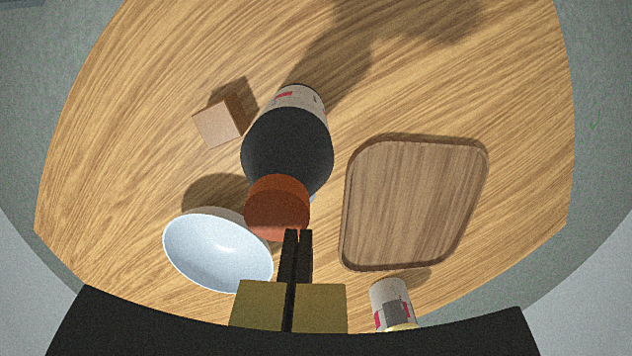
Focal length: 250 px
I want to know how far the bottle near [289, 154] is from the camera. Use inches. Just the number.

4.9

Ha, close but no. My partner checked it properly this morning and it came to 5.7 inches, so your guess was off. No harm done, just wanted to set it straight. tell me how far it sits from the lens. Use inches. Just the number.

5.7

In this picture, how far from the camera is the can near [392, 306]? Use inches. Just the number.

16.9

